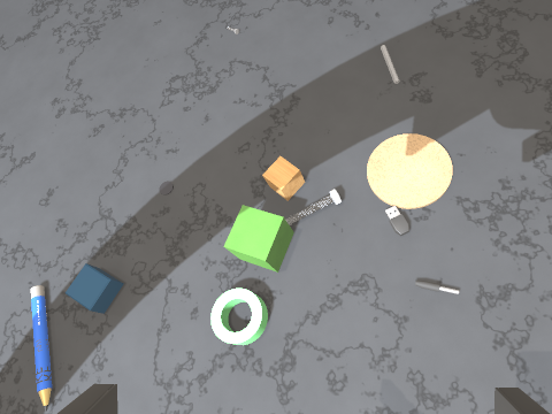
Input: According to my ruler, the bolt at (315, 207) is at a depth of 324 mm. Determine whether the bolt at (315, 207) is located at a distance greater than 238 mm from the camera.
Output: yes
